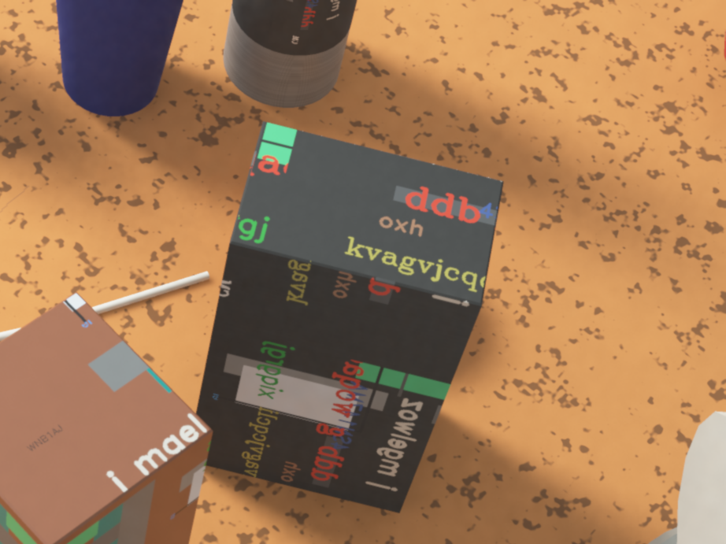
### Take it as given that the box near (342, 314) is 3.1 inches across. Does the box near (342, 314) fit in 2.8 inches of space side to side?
no

